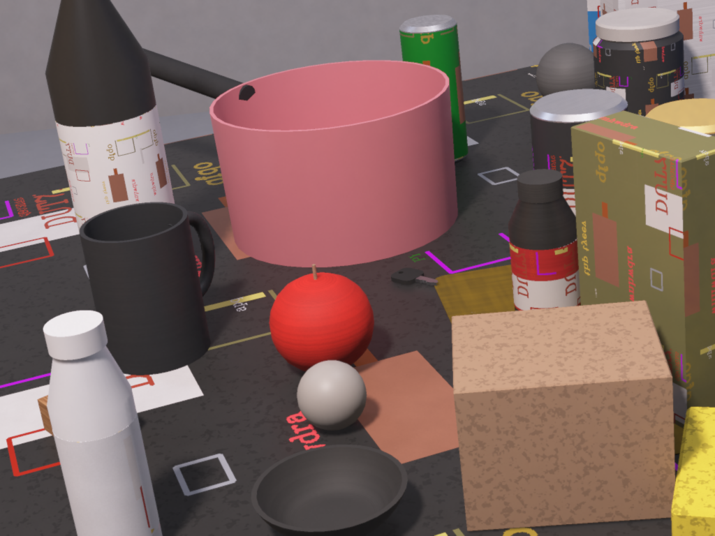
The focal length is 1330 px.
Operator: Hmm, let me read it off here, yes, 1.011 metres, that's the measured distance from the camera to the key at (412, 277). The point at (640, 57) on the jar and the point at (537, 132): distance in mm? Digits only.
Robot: 237
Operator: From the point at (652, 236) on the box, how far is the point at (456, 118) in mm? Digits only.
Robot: 509
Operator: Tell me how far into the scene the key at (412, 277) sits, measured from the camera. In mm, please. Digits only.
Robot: 1011
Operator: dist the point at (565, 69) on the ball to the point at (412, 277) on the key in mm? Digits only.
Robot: 413
